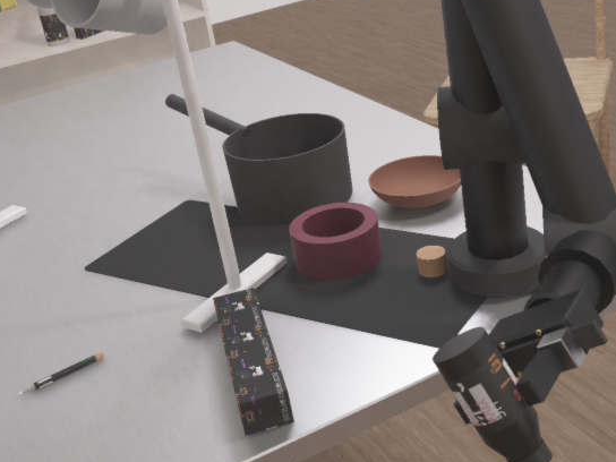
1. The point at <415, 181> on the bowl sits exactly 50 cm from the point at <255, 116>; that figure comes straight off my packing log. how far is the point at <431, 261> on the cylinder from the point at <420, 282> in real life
2.9 cm.
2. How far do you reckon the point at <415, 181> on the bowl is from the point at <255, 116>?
50 cm.
